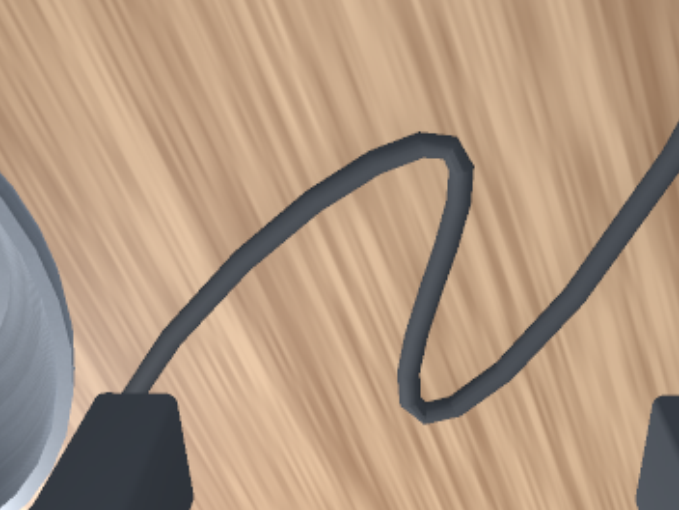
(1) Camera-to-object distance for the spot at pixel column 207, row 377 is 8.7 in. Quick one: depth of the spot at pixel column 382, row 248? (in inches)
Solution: 7.8
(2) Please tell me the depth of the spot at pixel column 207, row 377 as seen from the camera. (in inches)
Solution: 8.7
